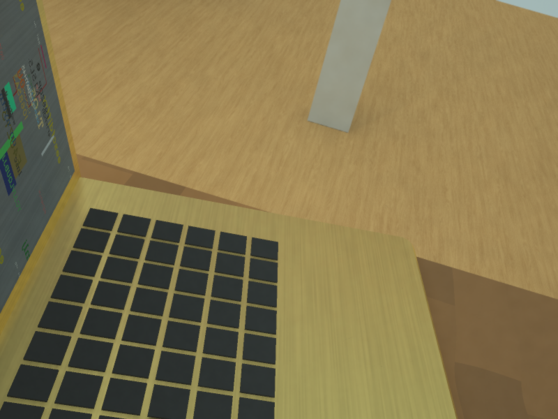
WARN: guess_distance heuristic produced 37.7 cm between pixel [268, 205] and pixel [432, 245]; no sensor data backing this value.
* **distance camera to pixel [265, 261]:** 35.2 cm.
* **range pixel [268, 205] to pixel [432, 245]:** 44.4 cm.
